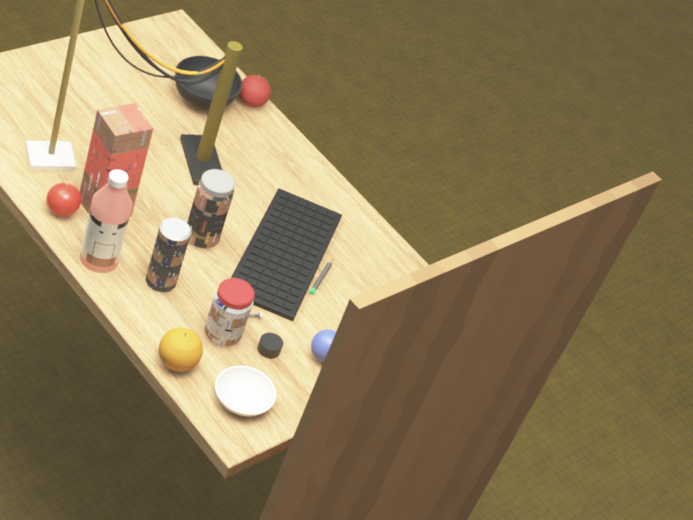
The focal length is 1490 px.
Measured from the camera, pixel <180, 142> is 2.82m away.
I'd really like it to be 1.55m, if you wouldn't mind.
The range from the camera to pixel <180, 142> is 2.82m.
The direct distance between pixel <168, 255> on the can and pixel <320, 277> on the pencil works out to 0.31m.
